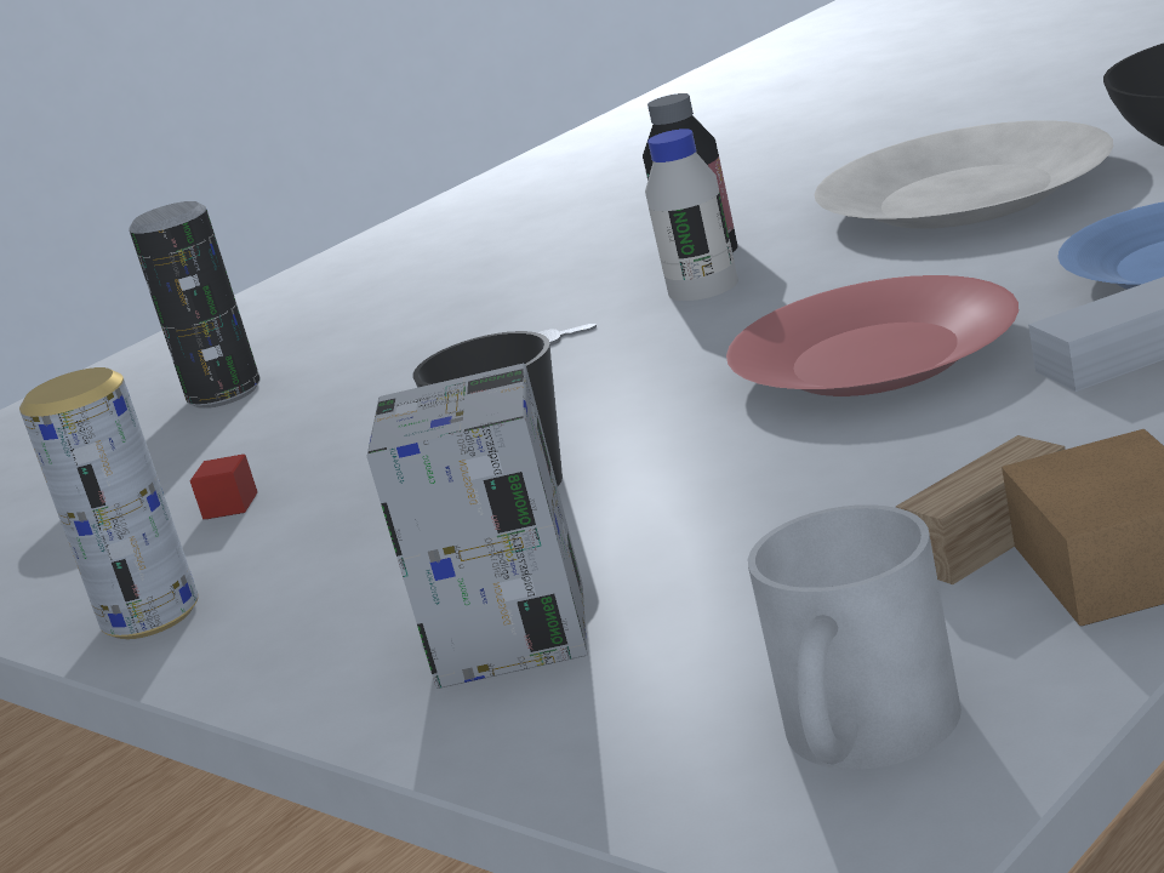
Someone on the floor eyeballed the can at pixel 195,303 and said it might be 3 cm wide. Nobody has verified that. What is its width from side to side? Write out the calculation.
Distance from the camera ~ 128.4 cm
Edges: (158, 317), (231, 292)
Size in pixels = sqrt((231 - 158)**2 + (317 - 292)**2) = 77 px
Focal length ~ 1910 px
Real size = distance from the camera * size in pixels / focal length = 128.4 * 77 / 1910 = 5.2 cm
